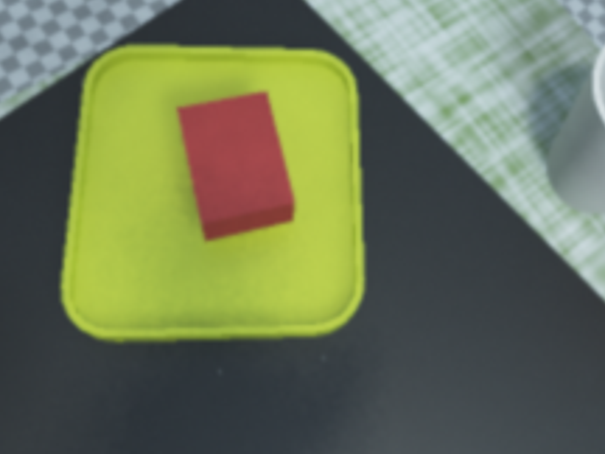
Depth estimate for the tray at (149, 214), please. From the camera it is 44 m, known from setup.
That 44 m doesn't fit this picture. I'd estimate 44.2 cm.

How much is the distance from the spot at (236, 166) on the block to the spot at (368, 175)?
Estimated: 8.2 cm.

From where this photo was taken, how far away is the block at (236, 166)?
It's roughly 41.6 cm from the lens.

